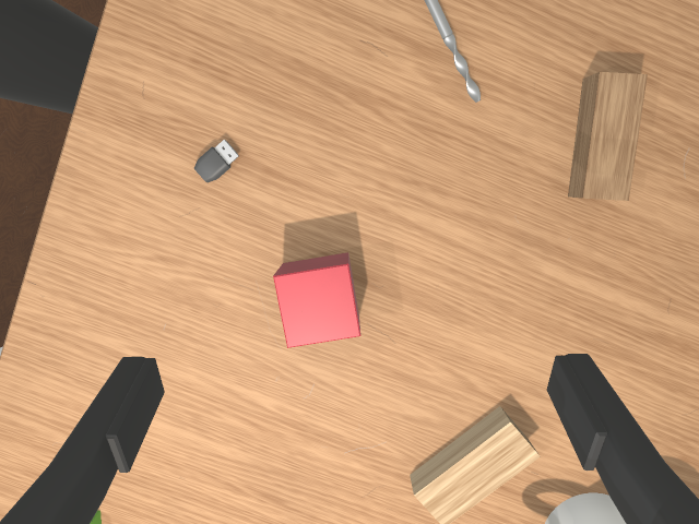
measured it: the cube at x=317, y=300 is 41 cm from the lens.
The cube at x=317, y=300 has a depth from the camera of 41 cm.
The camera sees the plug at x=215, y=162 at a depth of 43.9 cm.
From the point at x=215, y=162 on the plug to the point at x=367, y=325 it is 20.6 cm.
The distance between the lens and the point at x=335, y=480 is 50.7 cm.
